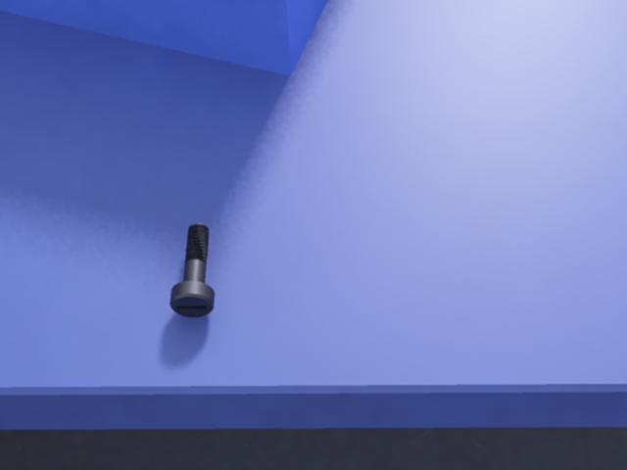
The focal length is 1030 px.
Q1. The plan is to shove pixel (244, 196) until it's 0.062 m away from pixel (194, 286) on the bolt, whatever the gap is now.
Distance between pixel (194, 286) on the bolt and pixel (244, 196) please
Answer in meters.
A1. The vector from pixel (194, 286) on the bolt to pixel (244, 196) has a length of 0.055 m.

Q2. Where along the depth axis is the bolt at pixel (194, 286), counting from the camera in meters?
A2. Relative to the camera, the bolt at pixel (194, 286) sits at a depth of 0.35 m.

